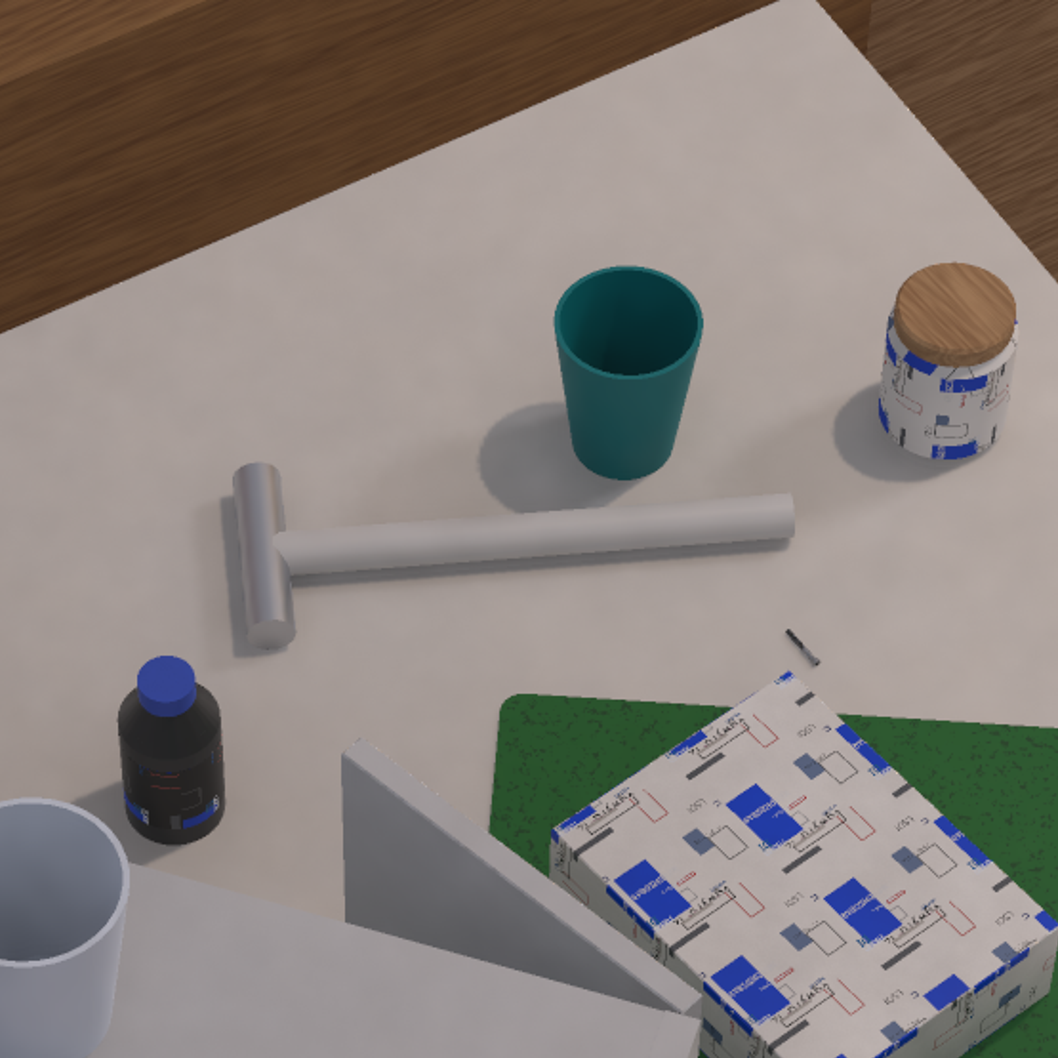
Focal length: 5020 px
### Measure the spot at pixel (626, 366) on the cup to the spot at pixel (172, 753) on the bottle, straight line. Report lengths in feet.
1.3 feet

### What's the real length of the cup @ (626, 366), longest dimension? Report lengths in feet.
0.4 feet

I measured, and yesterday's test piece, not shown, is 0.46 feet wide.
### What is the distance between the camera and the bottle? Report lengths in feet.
8.5 feet

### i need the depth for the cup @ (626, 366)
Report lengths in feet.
9.2 feet

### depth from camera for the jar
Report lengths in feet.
9 feet

